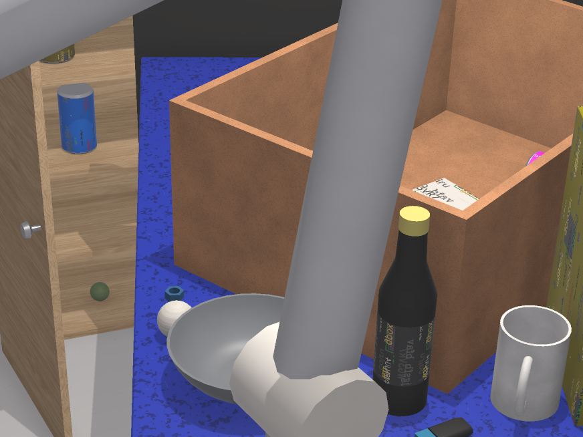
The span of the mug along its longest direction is 0.12 metres.
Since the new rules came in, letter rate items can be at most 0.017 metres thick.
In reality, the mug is 0.07 metres wide.
